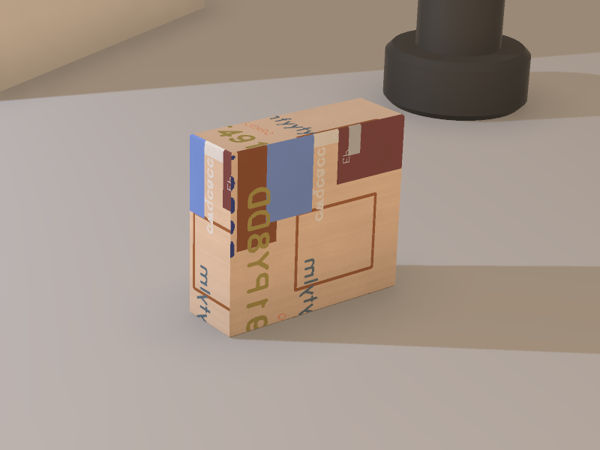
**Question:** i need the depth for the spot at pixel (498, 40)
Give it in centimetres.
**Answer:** 87.8 centimetres

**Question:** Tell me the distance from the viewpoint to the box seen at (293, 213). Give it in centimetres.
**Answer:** 59.8 centimetres

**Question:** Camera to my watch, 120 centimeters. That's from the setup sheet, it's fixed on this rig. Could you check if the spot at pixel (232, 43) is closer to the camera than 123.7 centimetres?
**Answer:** yes

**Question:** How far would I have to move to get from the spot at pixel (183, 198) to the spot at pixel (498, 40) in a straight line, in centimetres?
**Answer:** 24.3 centimetres

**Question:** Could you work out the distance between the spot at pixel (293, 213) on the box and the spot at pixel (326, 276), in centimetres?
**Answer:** 3.8 centimetres

